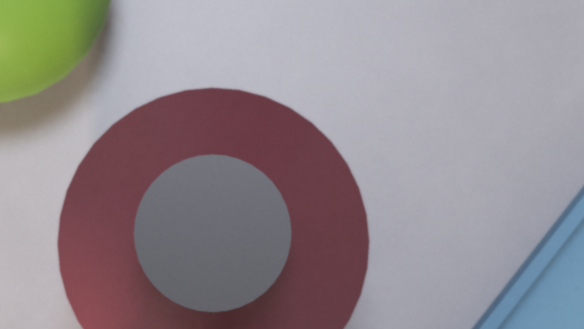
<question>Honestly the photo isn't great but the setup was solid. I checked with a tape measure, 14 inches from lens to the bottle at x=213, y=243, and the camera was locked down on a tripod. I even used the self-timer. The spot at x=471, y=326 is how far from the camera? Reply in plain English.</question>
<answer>The depth is 19.5 inches.</answer>
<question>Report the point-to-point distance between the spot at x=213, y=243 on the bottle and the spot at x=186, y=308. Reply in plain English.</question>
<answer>0.9 inches</answer>
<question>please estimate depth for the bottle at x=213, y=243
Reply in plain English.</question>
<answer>That's given as 14 inches.</answer>
